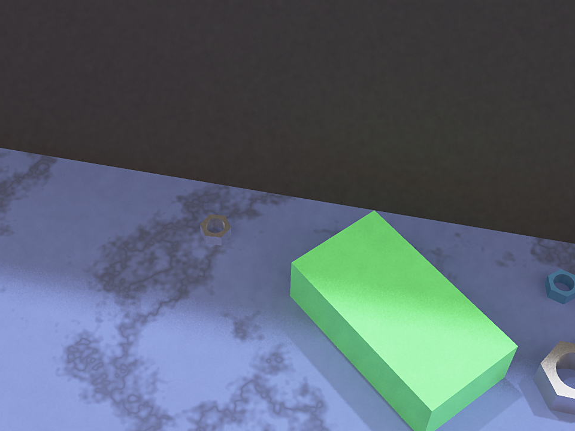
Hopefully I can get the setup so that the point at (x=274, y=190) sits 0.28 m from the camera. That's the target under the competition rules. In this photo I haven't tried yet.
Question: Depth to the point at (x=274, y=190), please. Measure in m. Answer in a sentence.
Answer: The camera is 0.34 m from the point at (x=274, y=190).

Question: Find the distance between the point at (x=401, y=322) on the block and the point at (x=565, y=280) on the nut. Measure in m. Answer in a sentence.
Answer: The distance is about 0.07 m.

